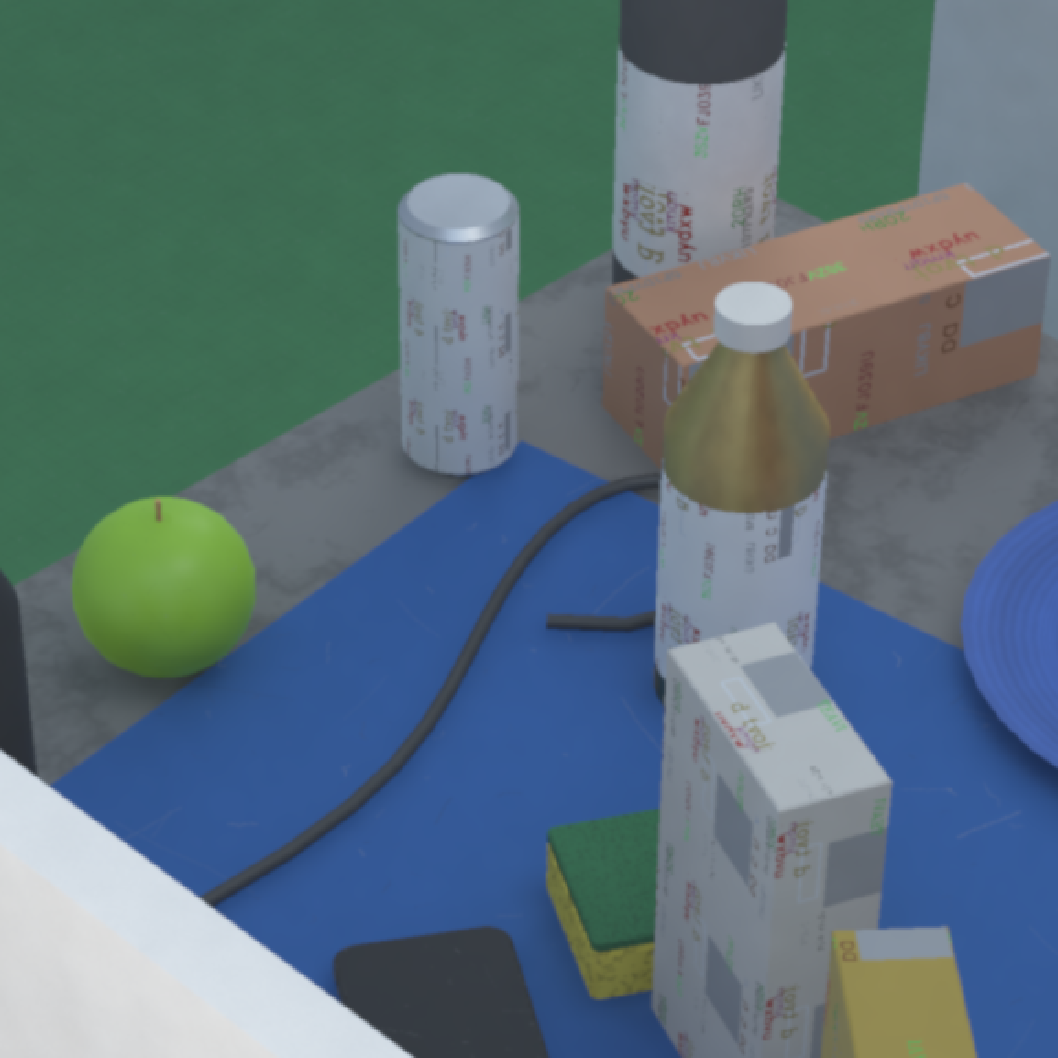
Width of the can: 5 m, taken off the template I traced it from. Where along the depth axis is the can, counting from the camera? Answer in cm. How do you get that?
5 m can't be right, so I'll go by the picture.
True size ~ 5.2 cm
Edges: (400, 325), (517, 325)
Size in the image = 517 - 400 = 117 px
Focal length ~ 3640 px
Distance from the camera = focal length * true size / size in the image = 3640 * 5.2 / 117 = 161.8 cm
